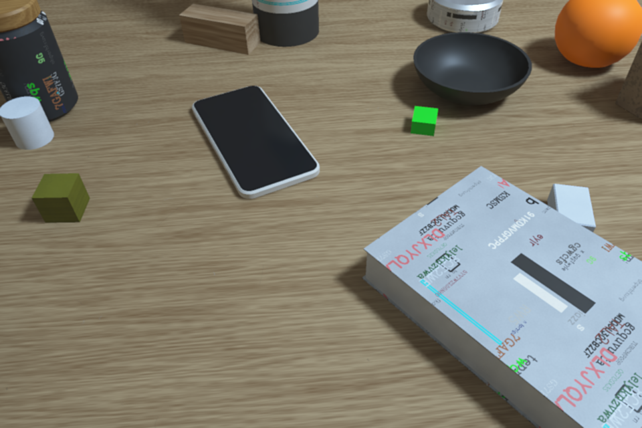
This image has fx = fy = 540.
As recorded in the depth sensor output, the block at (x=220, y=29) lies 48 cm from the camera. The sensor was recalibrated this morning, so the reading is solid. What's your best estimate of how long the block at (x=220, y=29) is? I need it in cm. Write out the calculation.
Depth = 48.0 cm (as stated)
Opposite edges: (181, 22), (258, 35)
Apparent size = sqrt((258 - 181)^2 + (35 - 22)^2) = 78 px
Real size = depth * apparent size / focal length = 48.0 * 78 / 540 = 6.9 cm
